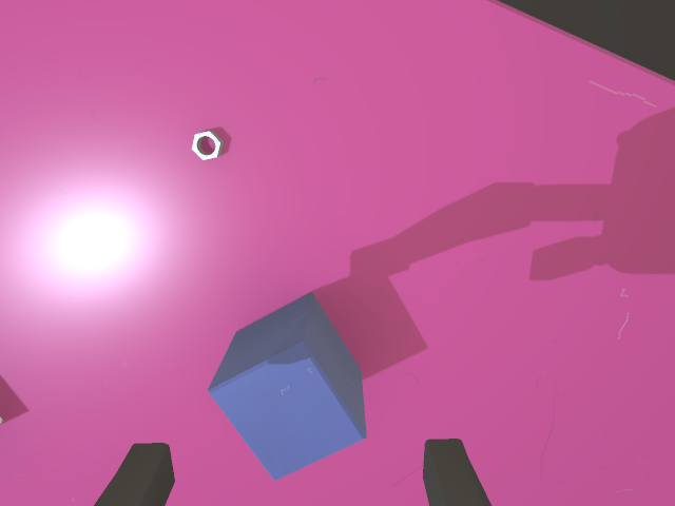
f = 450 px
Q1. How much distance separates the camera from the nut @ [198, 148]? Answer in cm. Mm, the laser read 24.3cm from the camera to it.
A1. 24.3

